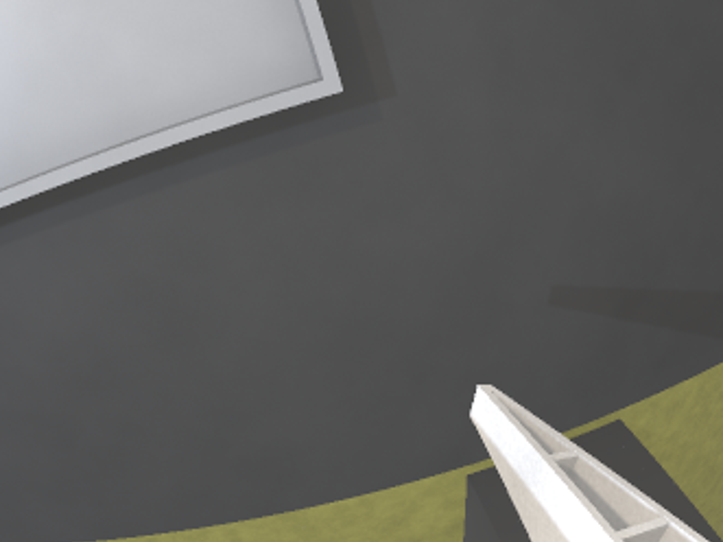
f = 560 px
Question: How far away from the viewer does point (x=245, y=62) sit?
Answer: Roughly 16.5 centimetres.

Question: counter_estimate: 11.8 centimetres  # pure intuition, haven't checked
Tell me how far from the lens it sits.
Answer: 16.5 centimetres.

